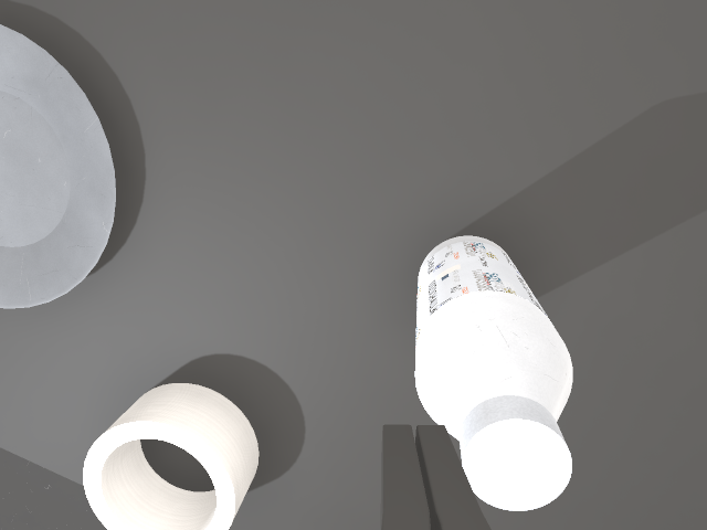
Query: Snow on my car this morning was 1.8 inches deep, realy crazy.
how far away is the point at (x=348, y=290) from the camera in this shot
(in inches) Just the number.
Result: 12.8
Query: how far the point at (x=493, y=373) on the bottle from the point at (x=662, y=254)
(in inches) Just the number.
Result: 7.4
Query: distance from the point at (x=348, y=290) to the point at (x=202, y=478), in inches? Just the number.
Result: 7.2
